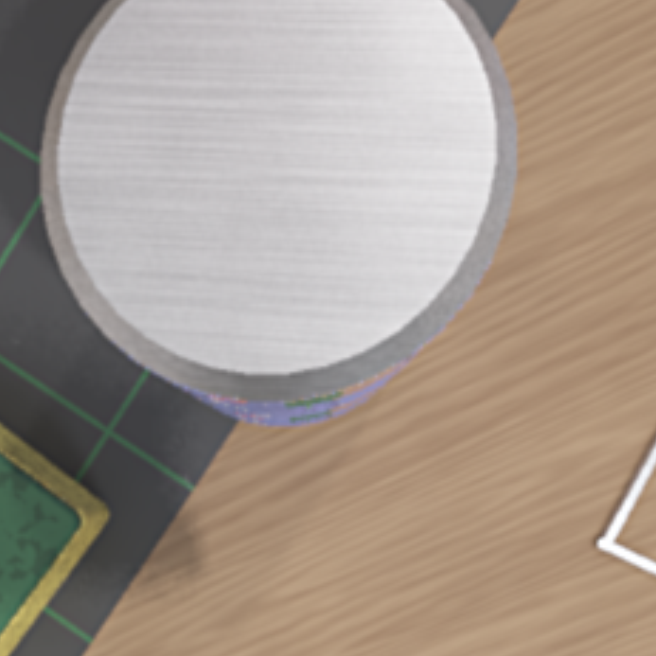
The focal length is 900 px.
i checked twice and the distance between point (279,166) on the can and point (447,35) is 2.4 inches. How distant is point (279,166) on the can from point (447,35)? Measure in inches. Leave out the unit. 2.4
